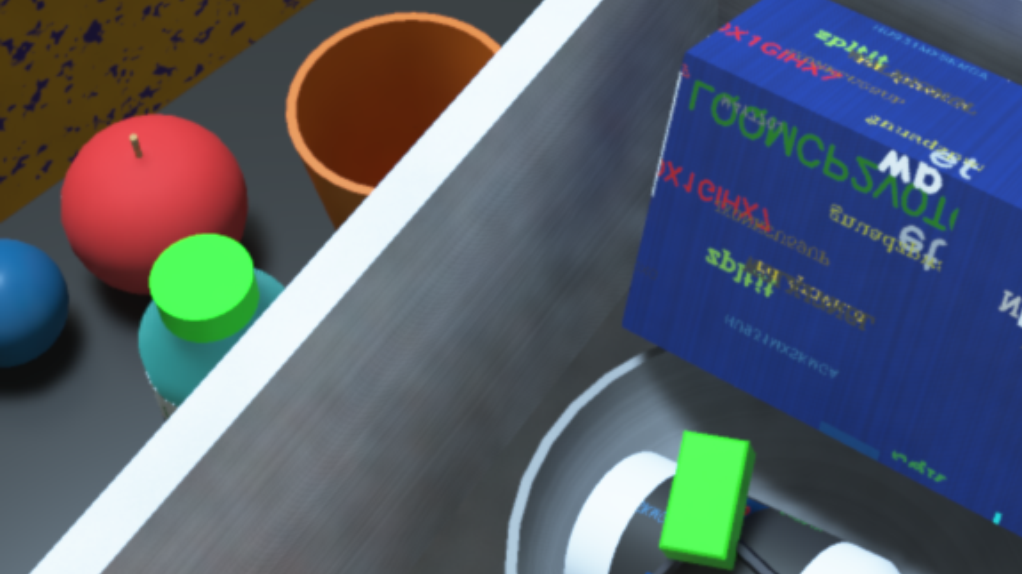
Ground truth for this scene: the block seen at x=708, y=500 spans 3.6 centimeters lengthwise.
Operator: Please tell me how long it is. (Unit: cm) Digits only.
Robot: 3.6
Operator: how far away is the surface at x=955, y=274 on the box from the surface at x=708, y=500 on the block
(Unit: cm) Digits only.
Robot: 9.8
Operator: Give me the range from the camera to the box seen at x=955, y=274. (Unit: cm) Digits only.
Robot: 61.2
